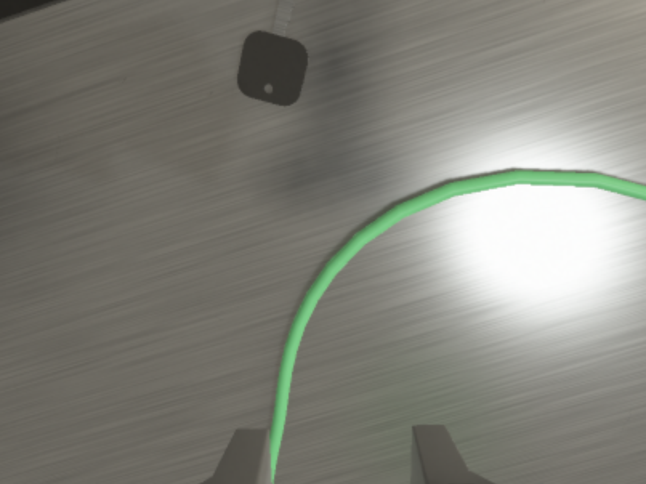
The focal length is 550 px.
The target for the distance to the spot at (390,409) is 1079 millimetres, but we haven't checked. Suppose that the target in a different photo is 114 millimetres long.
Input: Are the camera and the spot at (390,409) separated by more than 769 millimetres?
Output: no
